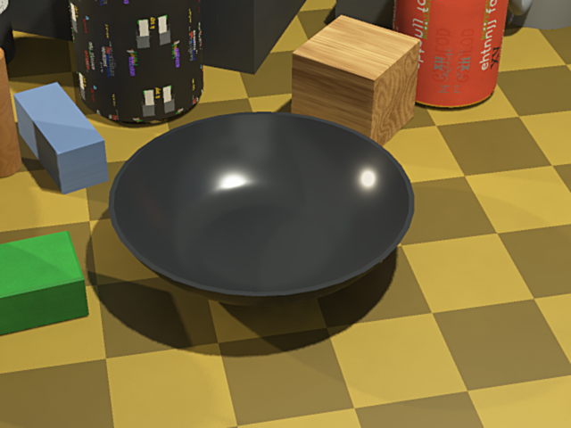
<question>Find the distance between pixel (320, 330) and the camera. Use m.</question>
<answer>0.598m.</answer>
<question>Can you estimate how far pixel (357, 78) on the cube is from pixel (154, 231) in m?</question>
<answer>approx 0.158m</answer>
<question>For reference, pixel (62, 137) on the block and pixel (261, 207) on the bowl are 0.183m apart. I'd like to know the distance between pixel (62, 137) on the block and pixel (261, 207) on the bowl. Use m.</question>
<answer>Straight line: 0.183m.</answer>
